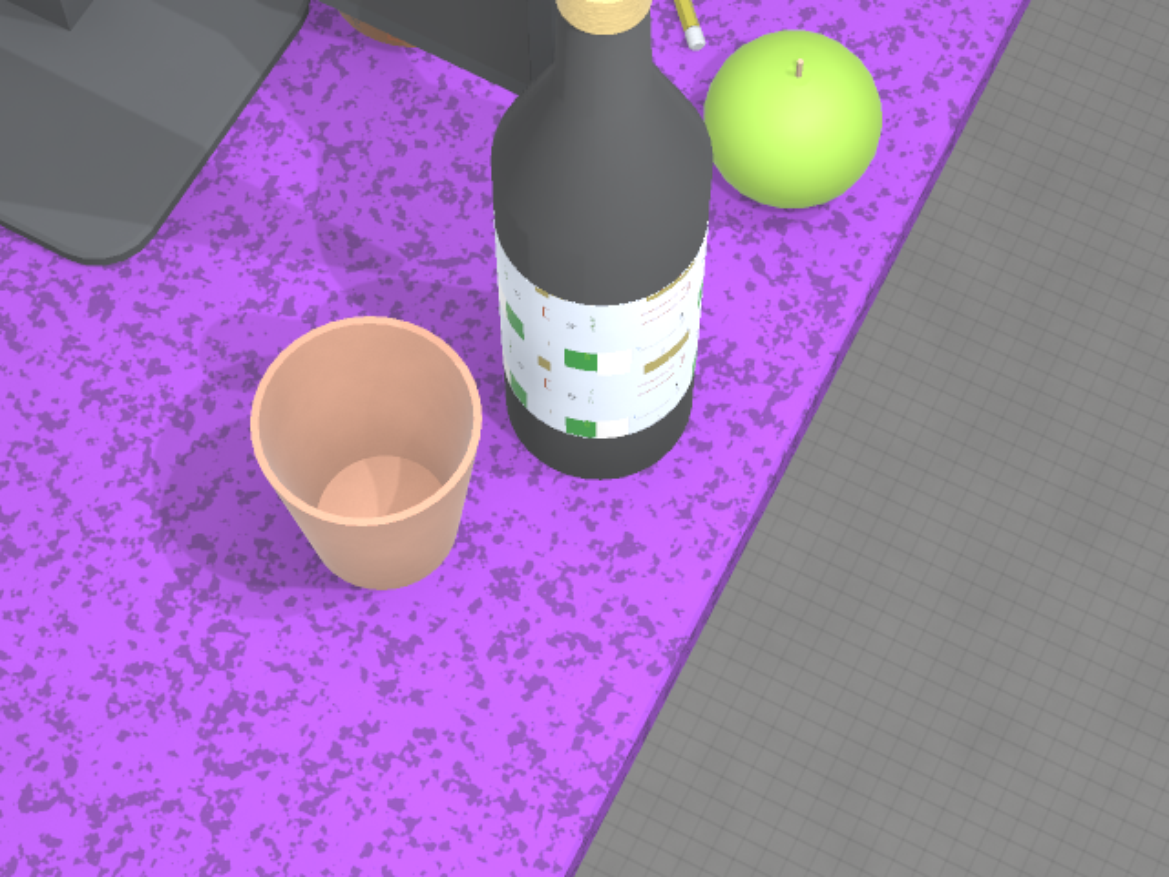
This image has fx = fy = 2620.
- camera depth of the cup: 103.9 centimeters
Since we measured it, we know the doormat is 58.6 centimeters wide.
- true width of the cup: 8.3 centimeters
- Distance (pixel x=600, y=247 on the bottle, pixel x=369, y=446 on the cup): 19.9 centimeters
